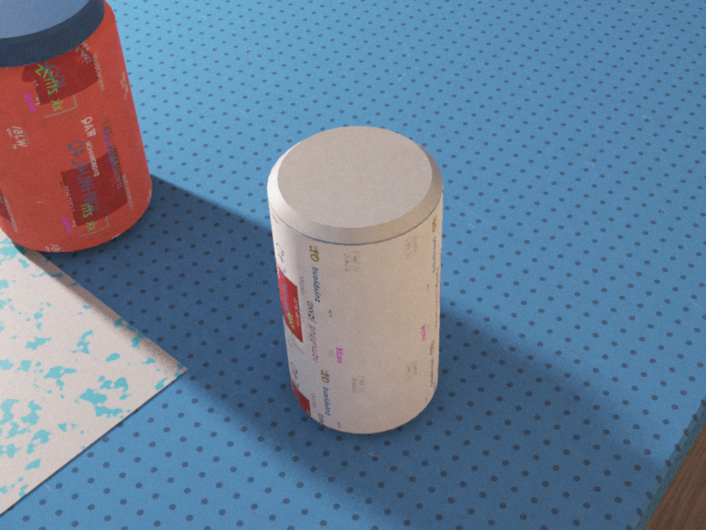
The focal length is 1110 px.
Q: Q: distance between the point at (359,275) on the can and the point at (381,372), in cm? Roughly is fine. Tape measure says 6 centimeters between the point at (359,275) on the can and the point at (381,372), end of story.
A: 6 centimeters
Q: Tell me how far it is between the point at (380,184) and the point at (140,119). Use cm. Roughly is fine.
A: Approximately 29 centimeters
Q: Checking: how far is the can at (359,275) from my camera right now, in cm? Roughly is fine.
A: Approximately 42 centimeters
